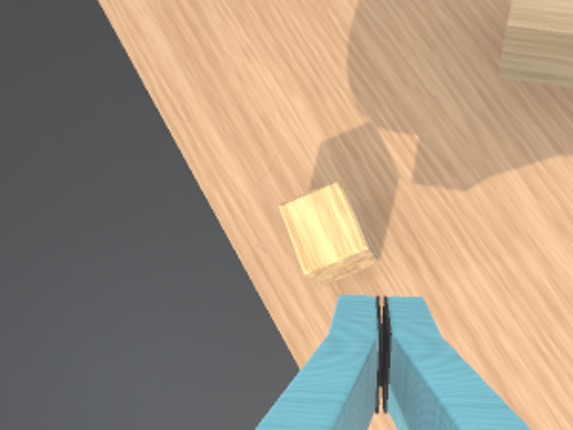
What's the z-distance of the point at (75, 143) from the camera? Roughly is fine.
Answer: 139 cm
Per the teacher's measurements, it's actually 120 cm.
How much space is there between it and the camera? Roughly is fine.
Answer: 120 cm
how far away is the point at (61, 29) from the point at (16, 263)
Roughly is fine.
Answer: 49 cm
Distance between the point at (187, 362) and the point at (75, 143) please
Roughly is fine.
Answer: 49 cm
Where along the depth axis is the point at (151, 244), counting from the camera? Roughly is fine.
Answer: 111 cm
